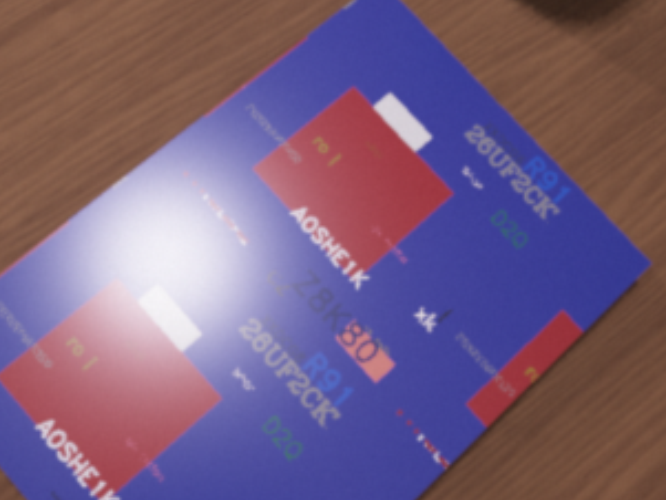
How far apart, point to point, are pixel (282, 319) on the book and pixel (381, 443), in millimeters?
approx. 47 millimeters
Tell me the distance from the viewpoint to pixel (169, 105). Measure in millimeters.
approx. 278 millimeters
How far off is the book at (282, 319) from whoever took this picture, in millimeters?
approx. 252 millimeters
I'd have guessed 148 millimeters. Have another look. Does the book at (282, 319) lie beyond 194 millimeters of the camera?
yes
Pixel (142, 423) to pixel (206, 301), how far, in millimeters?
approx. 40 millimeters
